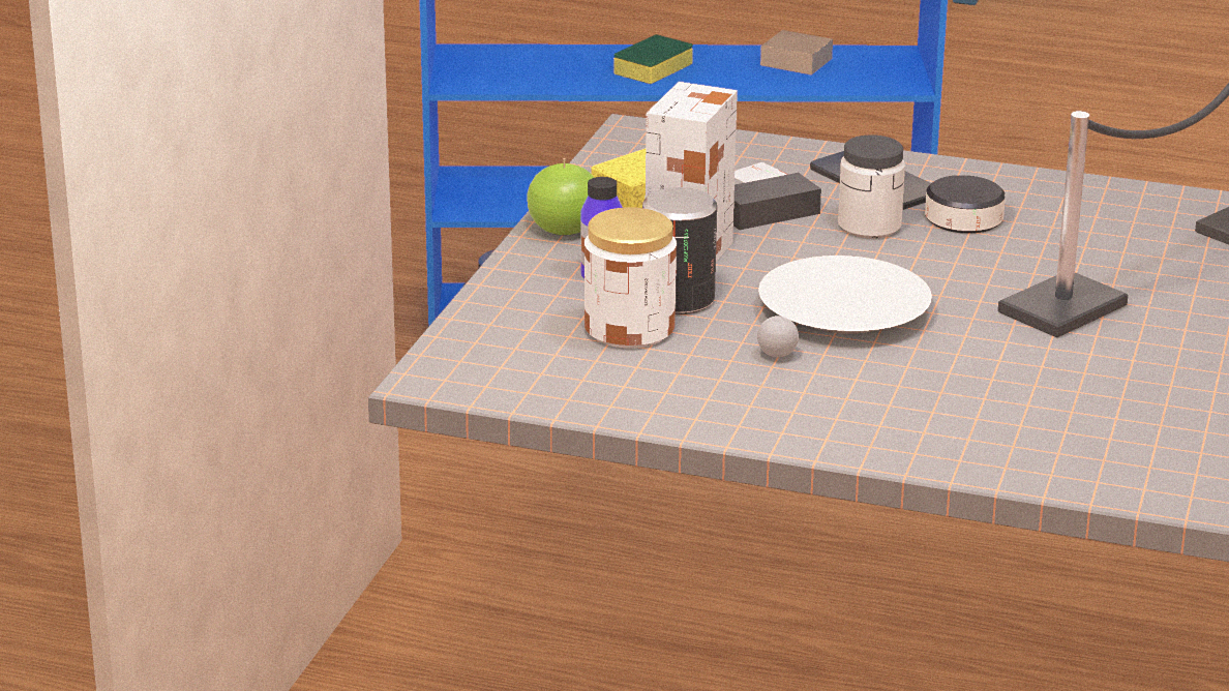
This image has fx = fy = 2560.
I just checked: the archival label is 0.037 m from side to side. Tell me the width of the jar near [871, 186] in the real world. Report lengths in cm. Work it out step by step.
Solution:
Distance from the camera ≈ 270.6 cm
Opposite edges: (840, 184), (903, 188)
Size in the image = √((903 − 840)² + (188 − 184)²) = 63 px
True size = distance from the camera × size in the image / focal length = 270.6 × 63 / 2560 = 6.7 cm
